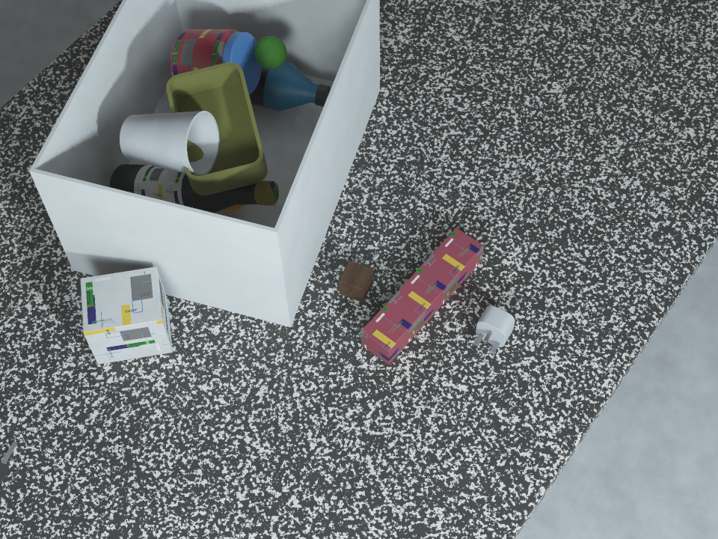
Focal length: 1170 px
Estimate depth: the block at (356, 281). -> It's 1.47 meters away.
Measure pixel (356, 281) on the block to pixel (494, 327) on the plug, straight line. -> About 0.18 meters, straight-line.
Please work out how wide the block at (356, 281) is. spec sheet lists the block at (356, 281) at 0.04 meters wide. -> From what you told me, 0.04 meters.
